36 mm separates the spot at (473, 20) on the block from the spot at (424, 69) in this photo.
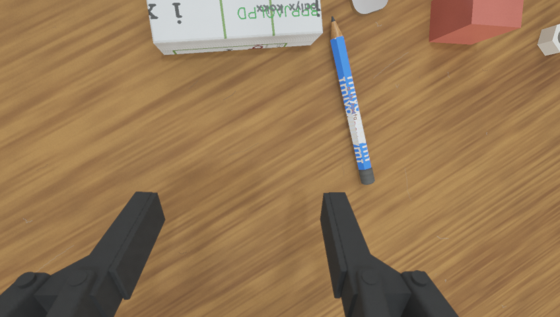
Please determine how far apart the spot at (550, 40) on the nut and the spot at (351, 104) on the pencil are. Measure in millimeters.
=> 139 mm
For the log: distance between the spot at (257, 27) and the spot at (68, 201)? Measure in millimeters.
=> 132 mm
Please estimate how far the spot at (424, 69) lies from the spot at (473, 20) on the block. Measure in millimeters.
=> 36 mm
